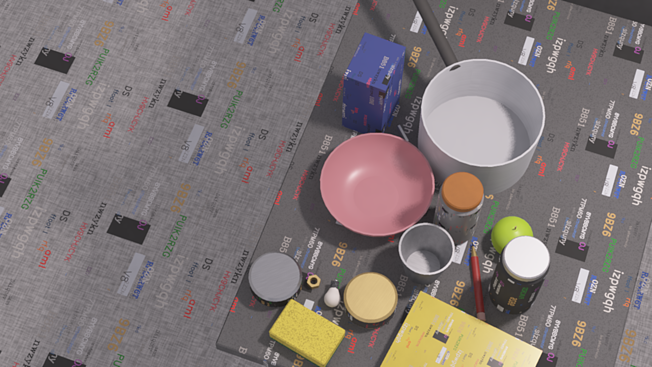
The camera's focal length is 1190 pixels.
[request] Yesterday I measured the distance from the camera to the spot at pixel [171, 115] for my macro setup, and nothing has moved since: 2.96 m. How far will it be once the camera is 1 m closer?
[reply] 1.96 m
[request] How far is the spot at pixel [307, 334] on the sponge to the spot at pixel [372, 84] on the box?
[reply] ~0.4 m
